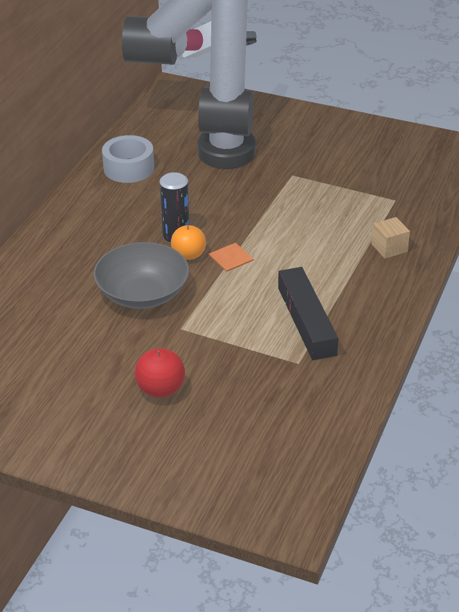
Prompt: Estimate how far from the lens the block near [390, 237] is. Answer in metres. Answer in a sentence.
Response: The z-distance from the camera to the block near [390, 237] is 2.25m.

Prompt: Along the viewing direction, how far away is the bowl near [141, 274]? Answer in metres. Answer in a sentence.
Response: The camera sees the bowl near [141, 274] at a depth of 2.23m.

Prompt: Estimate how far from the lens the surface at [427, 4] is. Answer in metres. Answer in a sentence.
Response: The distance between the lens and the surface at [427, 4] is 5.01m.

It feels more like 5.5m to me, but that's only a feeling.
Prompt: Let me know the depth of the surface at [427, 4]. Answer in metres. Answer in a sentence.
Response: Seen from the camera, the surface at [427, 4] lies at a depth of 5.01m.

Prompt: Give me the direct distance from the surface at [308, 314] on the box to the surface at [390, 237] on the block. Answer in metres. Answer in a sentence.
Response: The segment joining the surface at [308, 314] on the box and the surface at [390, 237] on the block has a length of 0.27m.

